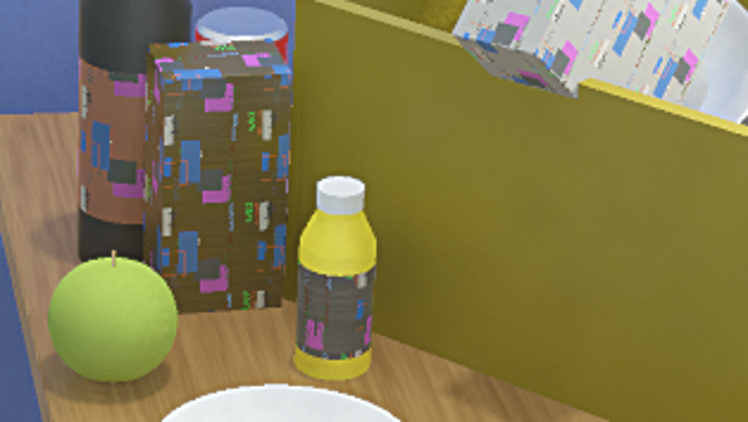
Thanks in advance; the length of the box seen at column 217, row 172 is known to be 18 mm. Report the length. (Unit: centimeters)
18 mm can't be right. It looks like about 18 centimetres.
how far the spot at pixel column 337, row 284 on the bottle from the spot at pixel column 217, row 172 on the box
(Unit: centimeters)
Roughly 13 centimetres
